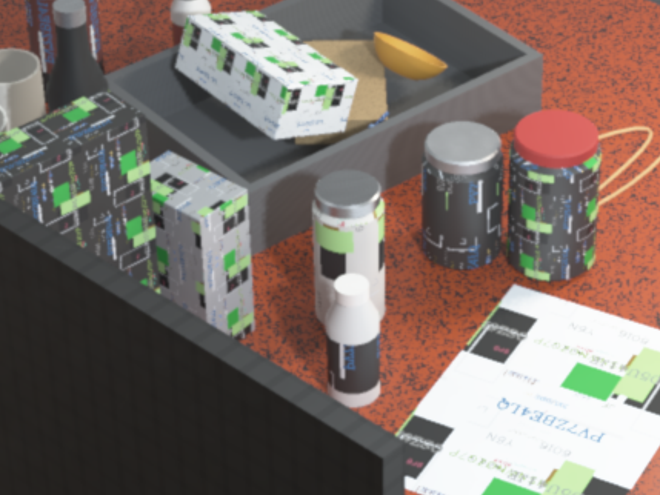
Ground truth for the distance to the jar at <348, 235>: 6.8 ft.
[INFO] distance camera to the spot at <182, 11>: 8.1 ft
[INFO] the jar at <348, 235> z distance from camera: 6.8 ft
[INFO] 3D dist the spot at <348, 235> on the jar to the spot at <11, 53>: 1.6 ft
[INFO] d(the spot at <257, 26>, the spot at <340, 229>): 1.3 ft
